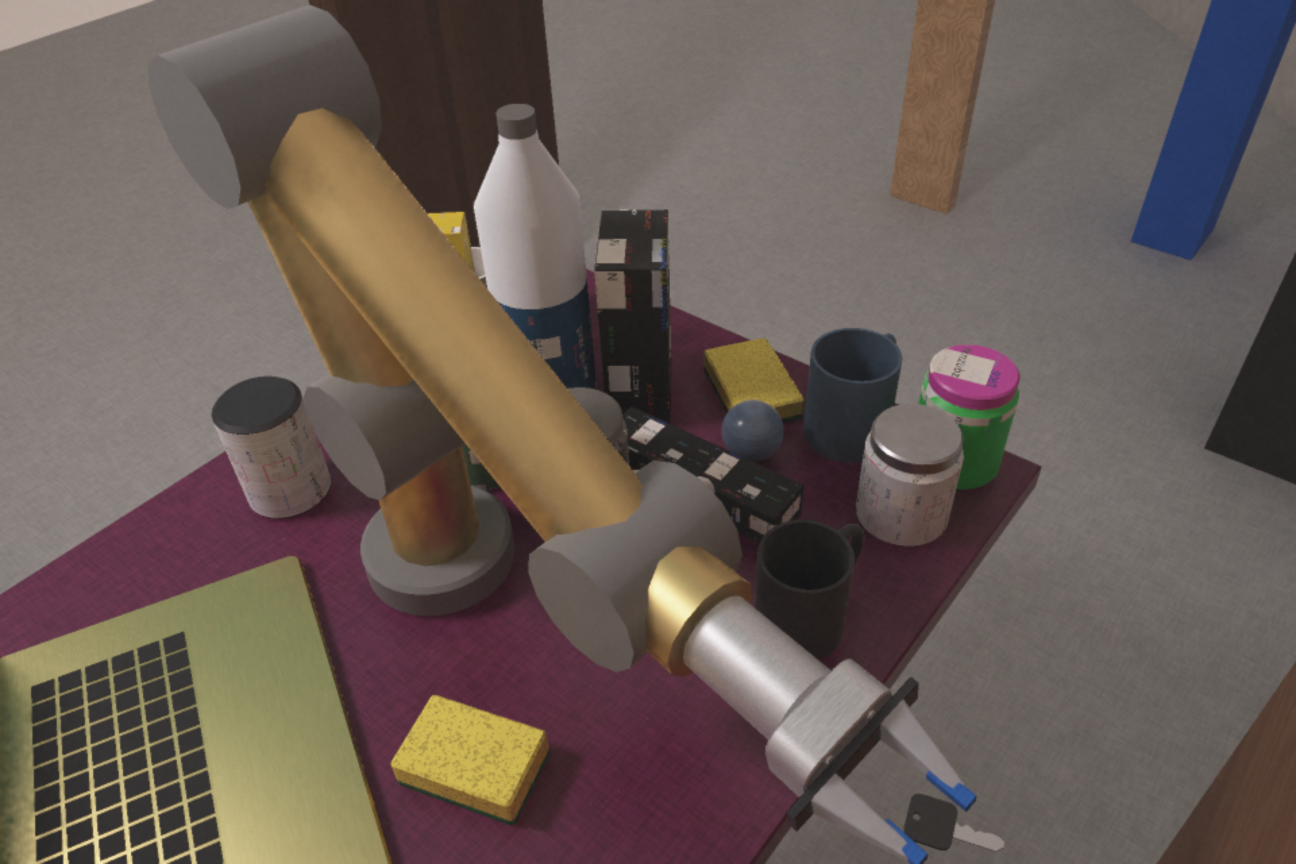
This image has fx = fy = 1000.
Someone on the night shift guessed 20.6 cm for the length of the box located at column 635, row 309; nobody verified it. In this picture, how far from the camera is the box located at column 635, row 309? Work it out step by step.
True size ≈ 18.0 cm
Edges: (630, 211), (635, 407)
Apparent size = √((635 − 630)² + (407 − 211)²) = 196 px
Distance from the camera = focal length × true size / apparent size = 1000 × 18.0 / 196 = 91.8 cm
